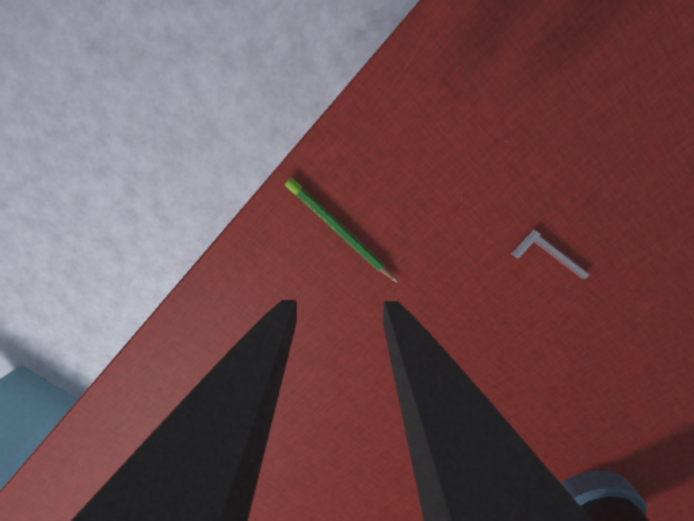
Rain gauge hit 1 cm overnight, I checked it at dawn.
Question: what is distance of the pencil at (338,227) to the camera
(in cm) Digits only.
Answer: 23.2

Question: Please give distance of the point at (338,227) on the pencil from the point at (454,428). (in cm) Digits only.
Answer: 17.2

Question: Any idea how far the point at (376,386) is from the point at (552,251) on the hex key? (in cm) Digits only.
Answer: 18.4

